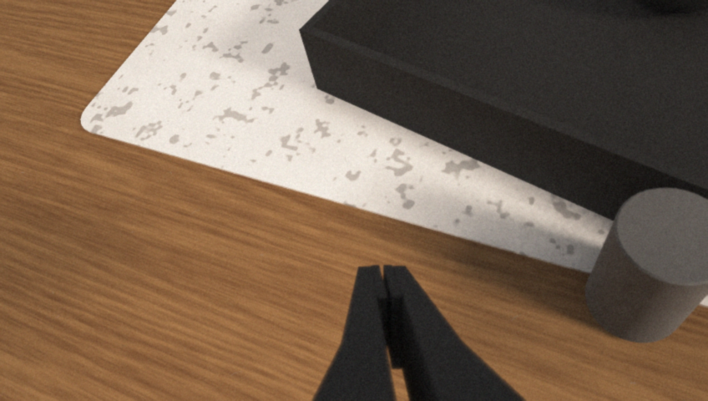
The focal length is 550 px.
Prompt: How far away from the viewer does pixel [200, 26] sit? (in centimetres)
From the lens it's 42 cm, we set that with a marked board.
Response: The camera is 42 cm from pixel [200, 26].

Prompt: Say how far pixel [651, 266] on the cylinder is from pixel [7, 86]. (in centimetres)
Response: I get 44.8 cm.

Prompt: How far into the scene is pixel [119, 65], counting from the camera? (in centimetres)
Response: That's 41.3 cm.

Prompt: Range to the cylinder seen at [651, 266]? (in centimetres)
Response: Depth: 19.7 cm.

